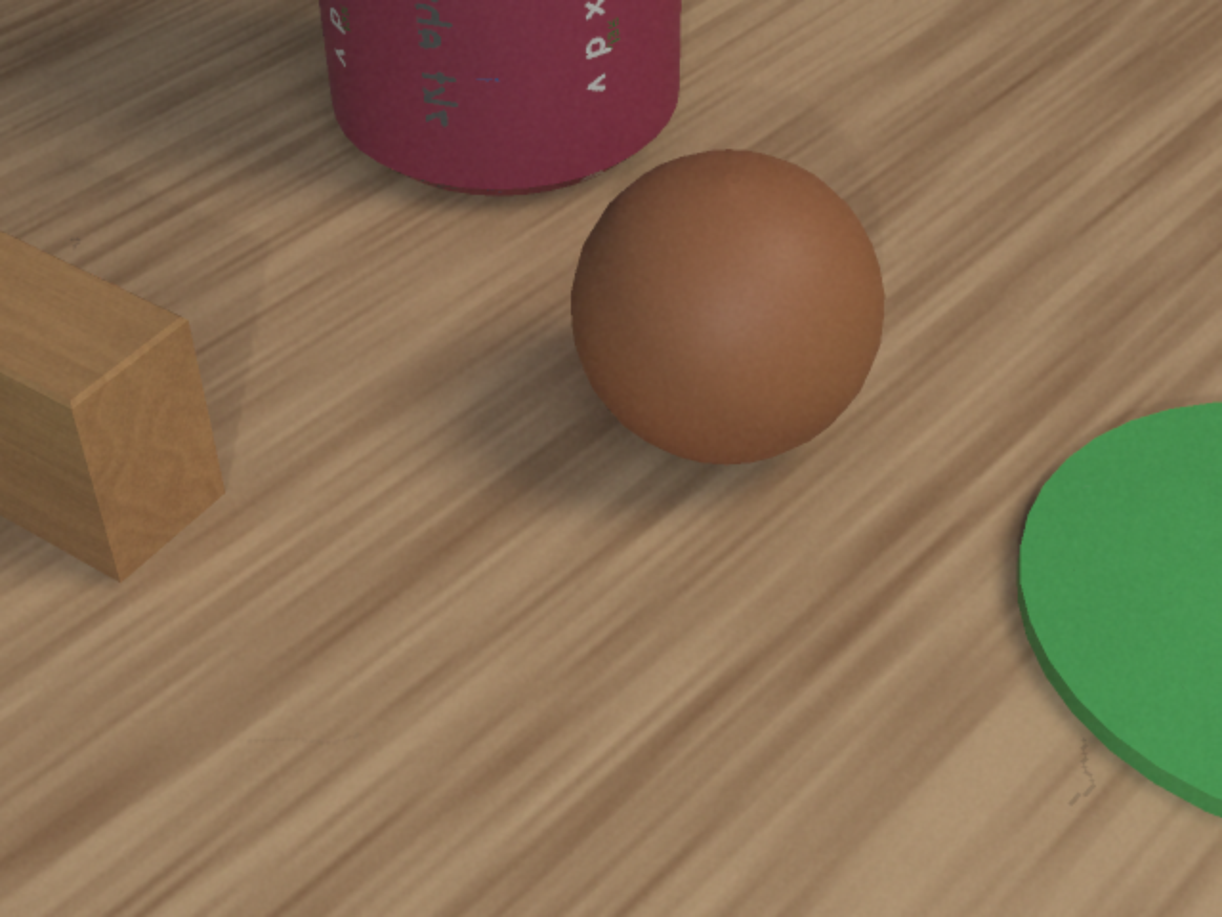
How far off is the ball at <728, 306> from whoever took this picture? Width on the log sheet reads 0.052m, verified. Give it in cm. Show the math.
True span ≈ 5.2 cm (your figure)
Edge pixels: (571, 306), (883, 306)
Span in the image = 883 - 571 = 312 px
Focal length ≈ 1850 px
Distance = focal length × true span / span in the image = 1850 × 5.2 / 312 = 30.8 cm
